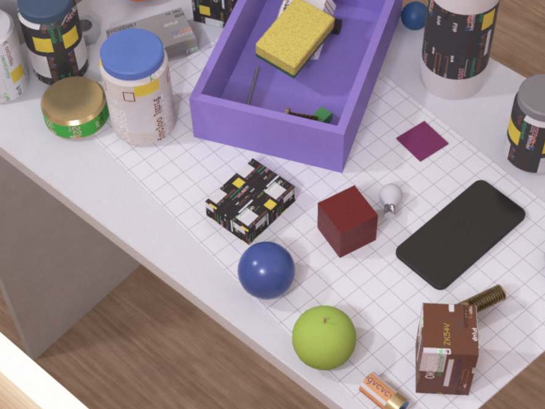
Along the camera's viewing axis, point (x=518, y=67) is 8 feet out.
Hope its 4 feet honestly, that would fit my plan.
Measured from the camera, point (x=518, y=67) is 8 feet away.
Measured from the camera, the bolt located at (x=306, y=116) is 5 feet away.
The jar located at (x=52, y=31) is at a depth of 5 feet.
